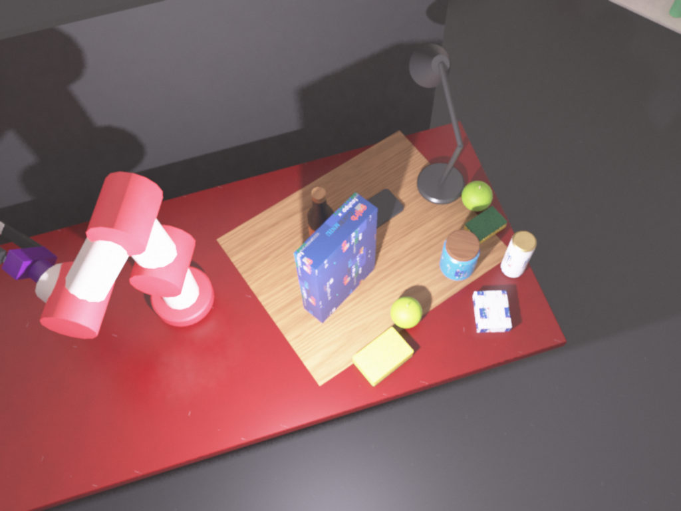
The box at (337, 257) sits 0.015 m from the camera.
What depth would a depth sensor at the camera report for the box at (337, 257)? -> I think there's been a mix-up: it looks like 1.36 m, not 0.015 m.
